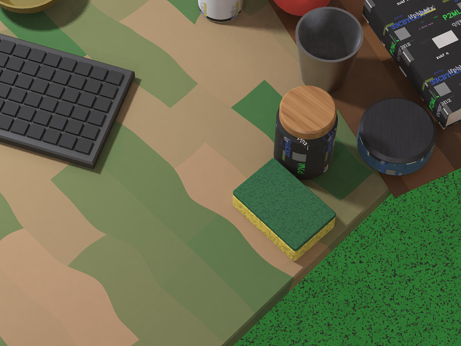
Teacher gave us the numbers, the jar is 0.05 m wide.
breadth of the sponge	0.05 m.
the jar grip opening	0.05 m.
